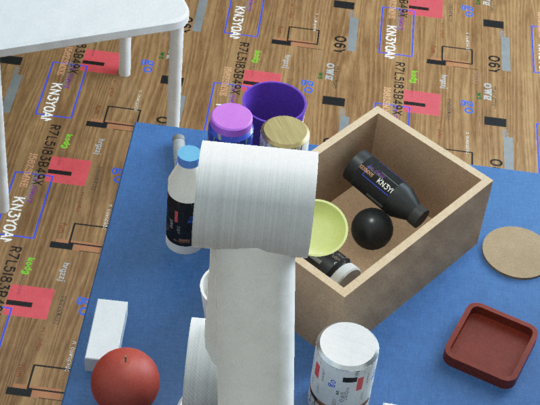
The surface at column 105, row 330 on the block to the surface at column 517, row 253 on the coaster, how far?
About 1.9ft.
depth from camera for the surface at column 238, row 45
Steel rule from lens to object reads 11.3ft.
11.3ft.
